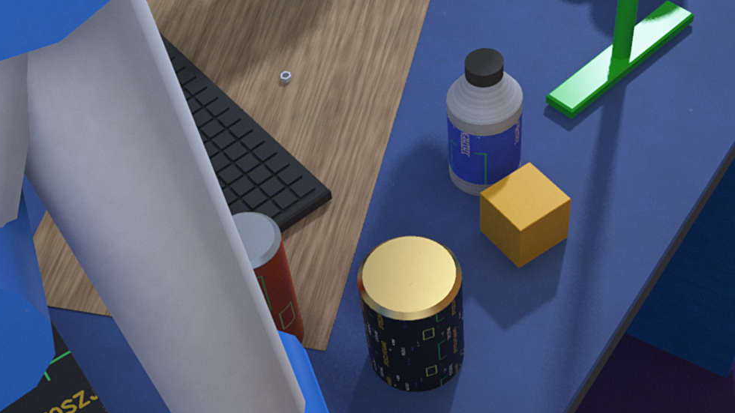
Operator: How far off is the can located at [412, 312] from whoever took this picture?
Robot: roughly 31in
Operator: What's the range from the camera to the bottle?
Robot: roughly 35.3in
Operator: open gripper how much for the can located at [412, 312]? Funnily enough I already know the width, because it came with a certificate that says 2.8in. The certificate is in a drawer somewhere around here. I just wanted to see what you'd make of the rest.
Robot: 2.8in
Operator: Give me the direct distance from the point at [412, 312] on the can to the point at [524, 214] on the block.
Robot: roughly 6.5in
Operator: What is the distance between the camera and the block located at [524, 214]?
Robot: roughly 35.4in
